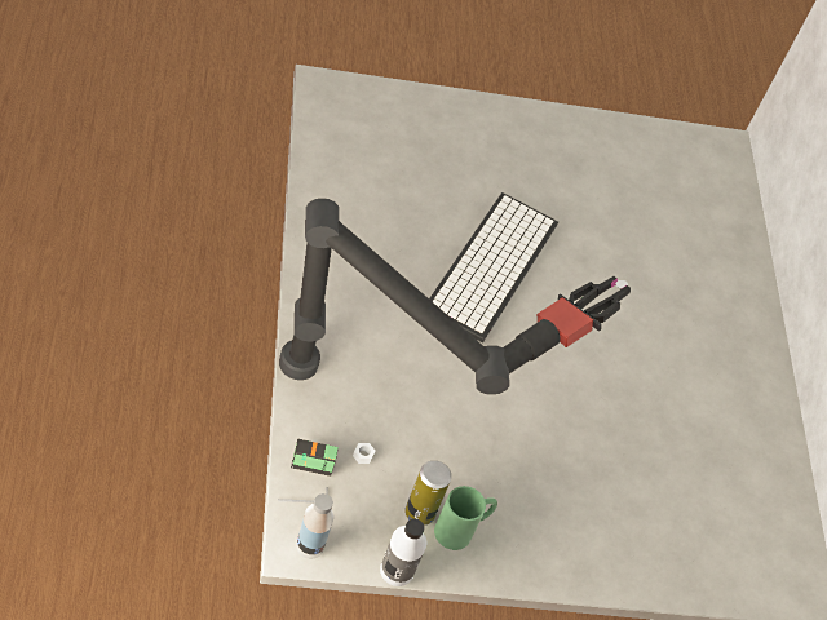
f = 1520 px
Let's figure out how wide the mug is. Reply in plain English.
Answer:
It measures about 7 centimeters.
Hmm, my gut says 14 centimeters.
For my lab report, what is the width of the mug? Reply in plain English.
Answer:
roughly 7 centimeters
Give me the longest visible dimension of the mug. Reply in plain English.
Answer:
It comes to about 11 centimeters.
